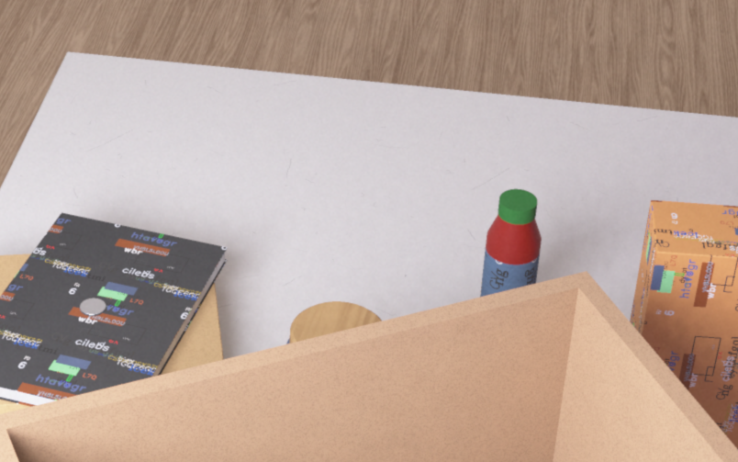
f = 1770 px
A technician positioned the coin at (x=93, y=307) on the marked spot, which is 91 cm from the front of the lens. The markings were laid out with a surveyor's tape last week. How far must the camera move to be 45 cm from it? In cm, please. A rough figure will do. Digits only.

46

